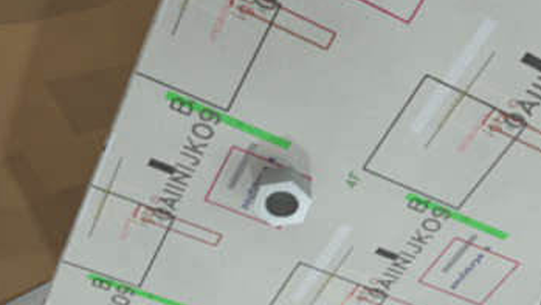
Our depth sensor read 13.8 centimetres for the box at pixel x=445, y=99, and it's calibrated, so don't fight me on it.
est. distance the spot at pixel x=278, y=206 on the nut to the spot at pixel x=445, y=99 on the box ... 4.9 centimetres
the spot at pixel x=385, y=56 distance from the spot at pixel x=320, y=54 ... 1.4 centimetres
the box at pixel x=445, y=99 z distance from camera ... 13.8 centimetres
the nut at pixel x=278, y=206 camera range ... 15.5 centimetres
